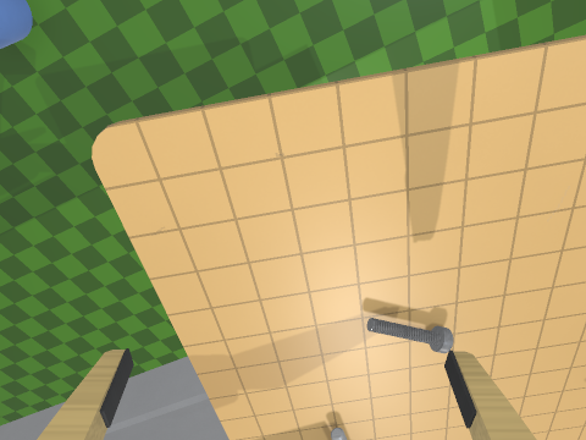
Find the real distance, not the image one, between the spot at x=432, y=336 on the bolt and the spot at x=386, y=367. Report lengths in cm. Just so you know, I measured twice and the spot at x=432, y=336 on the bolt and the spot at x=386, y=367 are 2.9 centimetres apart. 2.9 cm, going by the figure you gave.
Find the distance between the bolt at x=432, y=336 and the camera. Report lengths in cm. The depth is 15.5 cm.
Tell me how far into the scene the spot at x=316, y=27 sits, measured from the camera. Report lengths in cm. 70 cm from the camera.
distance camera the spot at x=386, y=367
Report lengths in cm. The depth is 17.4 cm.
